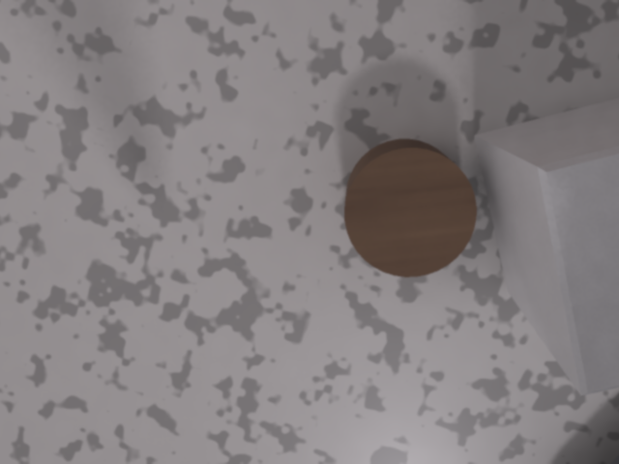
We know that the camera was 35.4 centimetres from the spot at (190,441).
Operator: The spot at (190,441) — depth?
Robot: Depth: 35.4 centimetres.
